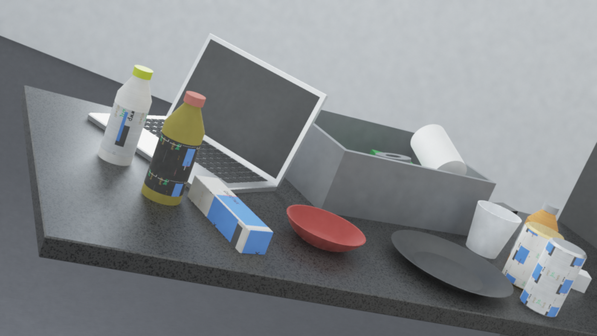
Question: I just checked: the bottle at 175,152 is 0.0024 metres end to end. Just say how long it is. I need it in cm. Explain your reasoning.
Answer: 0.0024 metres can't be right, so I'll go by the picture.
Depth ≈ 119.0 cm
Edges: (158, 202), (196, 93)
Span in pixels = sqrt((196 - 158)^2 + (202 - 93)^2) = 115 px
Focal length ≈ 820 px
True span = depth * span in pixels / focal length = 119.0 * 115 / 820 = 16.7 cm
